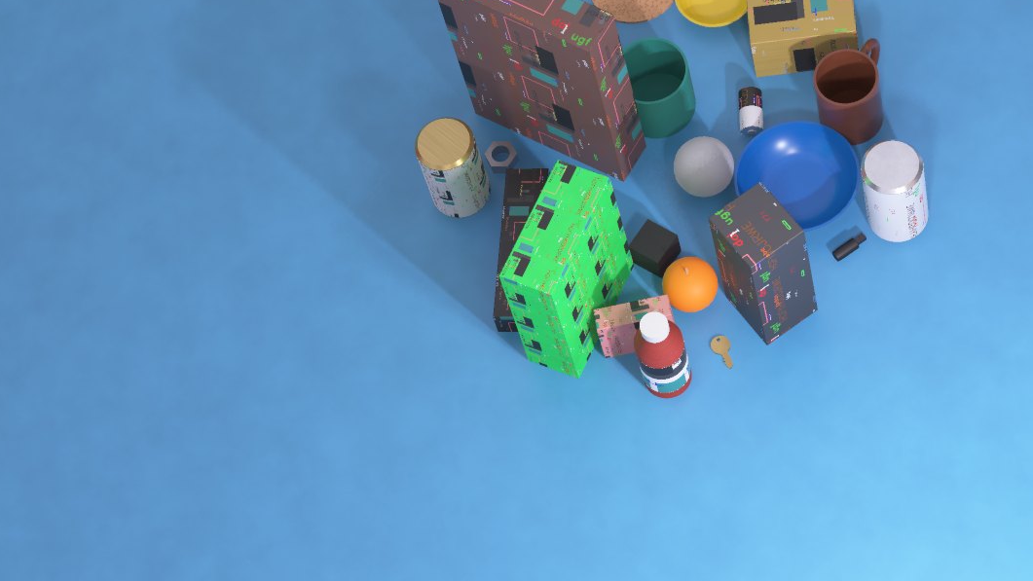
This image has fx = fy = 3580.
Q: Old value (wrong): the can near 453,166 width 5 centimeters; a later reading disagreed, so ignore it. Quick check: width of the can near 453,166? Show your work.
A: Depth ≈ 389.2 cm
Edges: (424, 177), (480, 158)
Apparent span = √((480 - 424)² + (177 - 158)²) = 59 px
Physical span = depth · apparent span / focal length = 389.2 · 59 / 3580 = 6.4 cm
